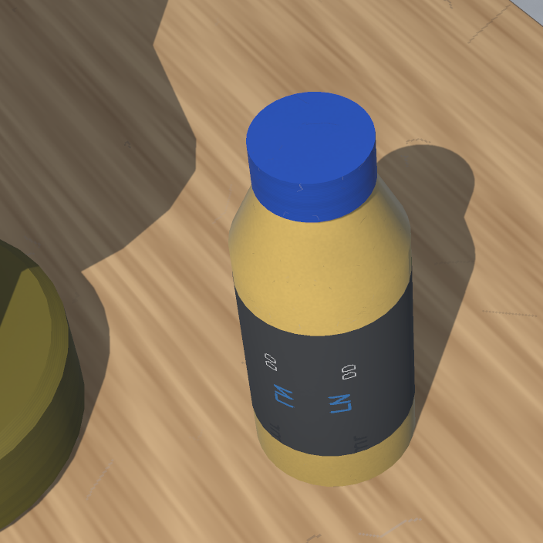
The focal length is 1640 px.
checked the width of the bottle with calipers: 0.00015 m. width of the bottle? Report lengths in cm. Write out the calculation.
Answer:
0.00015 m can't be right, so I'll go by the picture.
Depth ≈ 40.6 cm
Edge pixels: (235, 292), (412, 286)
Size in the image = √((412 - 235)² + (292 - 286)²) = 177 px
True size = depth · size in the image / focal length = 40.6 · 177 / 1640 = 4.4 cm
